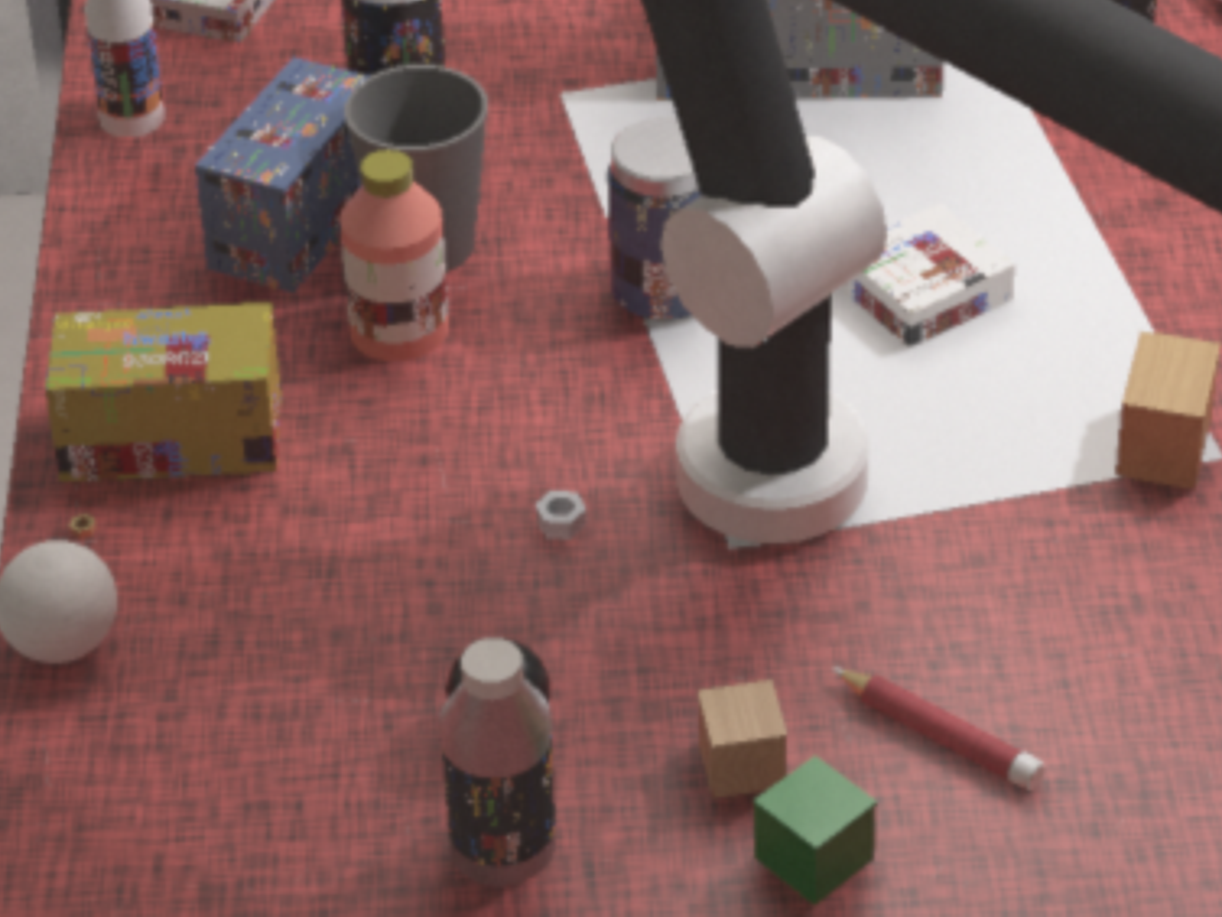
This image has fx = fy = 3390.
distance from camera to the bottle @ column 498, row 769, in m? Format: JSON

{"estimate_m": 1.71}

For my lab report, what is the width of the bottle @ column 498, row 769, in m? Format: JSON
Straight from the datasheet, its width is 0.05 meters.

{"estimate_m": 0.05}

